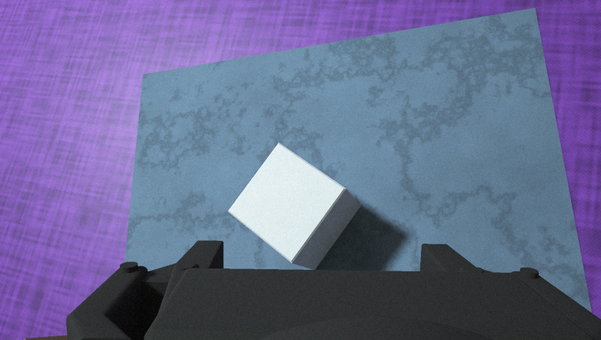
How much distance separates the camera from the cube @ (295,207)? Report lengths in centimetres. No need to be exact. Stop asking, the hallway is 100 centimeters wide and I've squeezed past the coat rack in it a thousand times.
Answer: approximately 23 centimeters
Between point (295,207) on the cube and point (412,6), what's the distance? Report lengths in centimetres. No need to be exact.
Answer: approximately 16 centimeters
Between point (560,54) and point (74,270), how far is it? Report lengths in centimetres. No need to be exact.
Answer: approximately 33 centimeters
